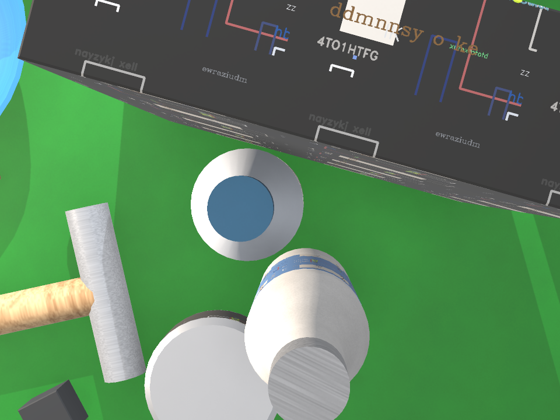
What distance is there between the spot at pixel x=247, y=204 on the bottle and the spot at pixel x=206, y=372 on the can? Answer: ~0.166 metres
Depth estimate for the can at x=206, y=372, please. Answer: ~0.494 metres
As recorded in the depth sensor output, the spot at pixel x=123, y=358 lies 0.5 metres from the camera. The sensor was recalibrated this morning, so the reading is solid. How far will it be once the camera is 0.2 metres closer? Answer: 0.3 metres
